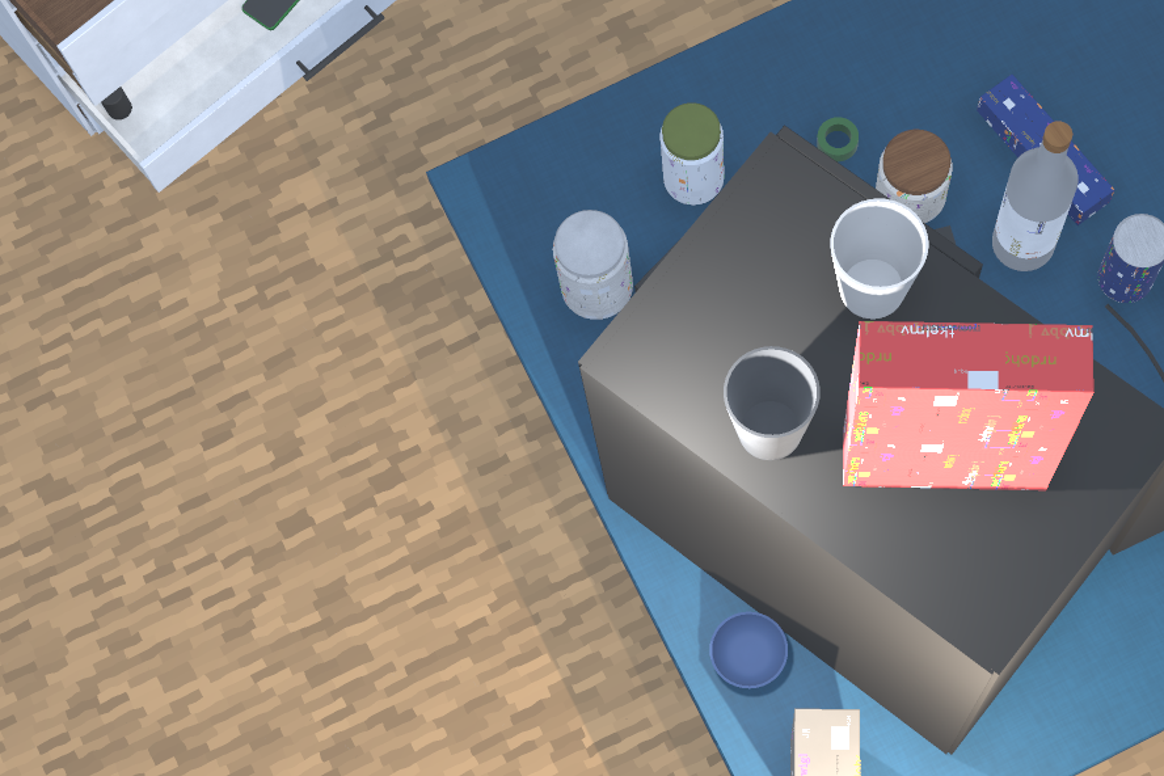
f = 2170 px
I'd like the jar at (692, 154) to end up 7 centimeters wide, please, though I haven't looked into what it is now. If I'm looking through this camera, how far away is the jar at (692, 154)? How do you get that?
Physical size: about 7.0 cm
Edge pixels: (662, 153), (722, 153)
Apparent size = 722 - 662 = 60 px
Distance from the camera = focal length * physical size / apparent size = 2170 * 7.0 / 60 = 253.2 cm
